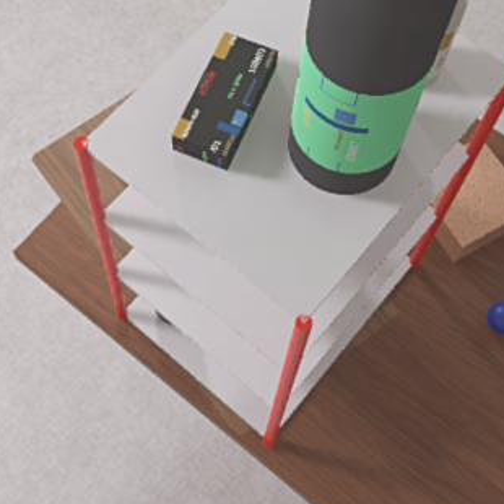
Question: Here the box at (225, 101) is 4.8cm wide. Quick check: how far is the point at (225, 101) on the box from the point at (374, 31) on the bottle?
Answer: 21.1cm

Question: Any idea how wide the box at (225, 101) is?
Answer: 4.8cm

